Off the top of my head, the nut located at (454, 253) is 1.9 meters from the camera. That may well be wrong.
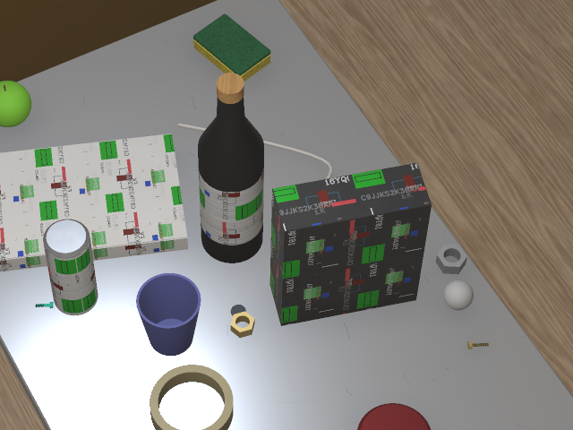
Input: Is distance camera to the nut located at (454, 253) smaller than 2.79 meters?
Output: yep
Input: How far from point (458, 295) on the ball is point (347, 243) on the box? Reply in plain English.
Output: I'd say 0.18 meters.
